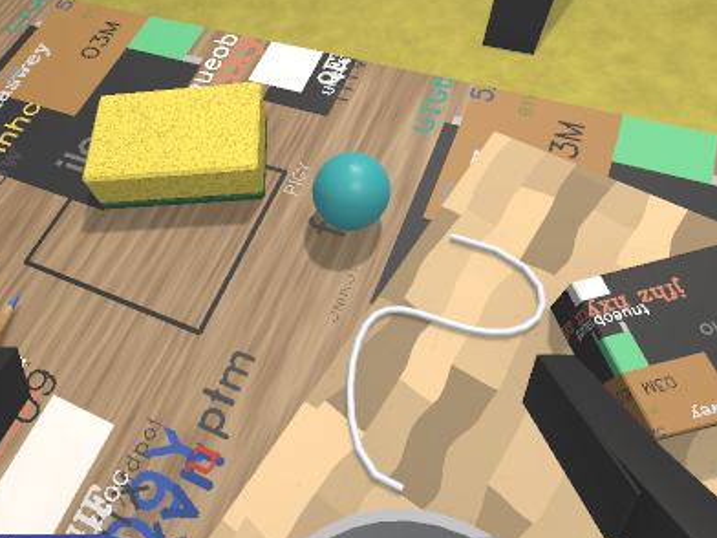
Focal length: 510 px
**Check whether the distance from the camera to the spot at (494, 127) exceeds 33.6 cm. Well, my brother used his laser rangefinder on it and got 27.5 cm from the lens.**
No

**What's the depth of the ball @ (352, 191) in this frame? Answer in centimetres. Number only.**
21.8

